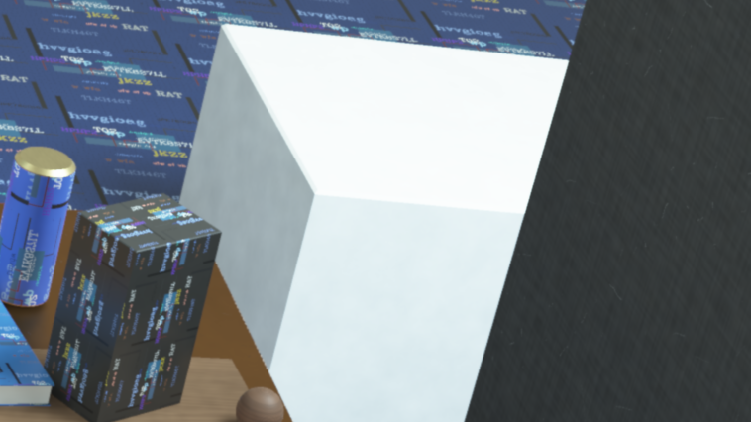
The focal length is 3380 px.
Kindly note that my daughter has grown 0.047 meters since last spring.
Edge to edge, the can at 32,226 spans 0.05 meters.
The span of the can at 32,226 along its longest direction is 0.14 meters.
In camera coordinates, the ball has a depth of 2.78 meters.
